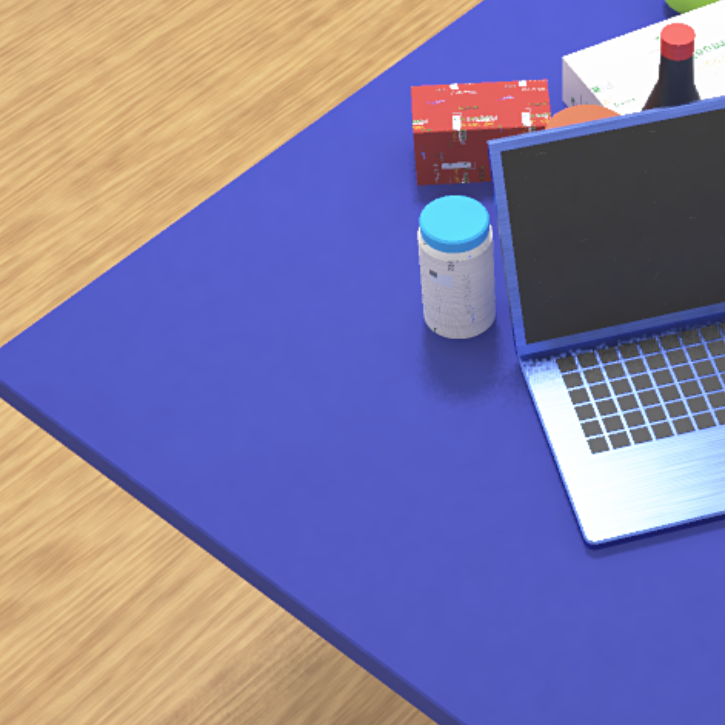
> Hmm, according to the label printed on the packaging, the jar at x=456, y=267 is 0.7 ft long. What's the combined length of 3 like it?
2.1 ft.
